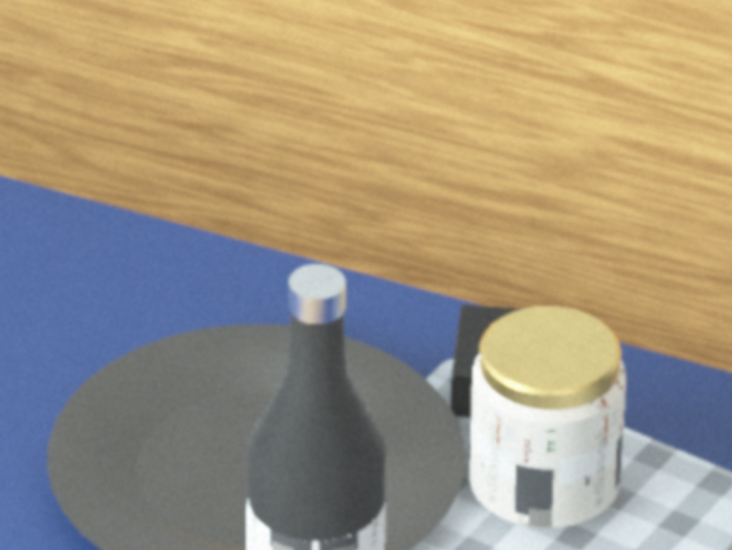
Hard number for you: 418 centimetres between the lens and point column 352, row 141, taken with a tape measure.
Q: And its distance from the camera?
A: 418 centimetres
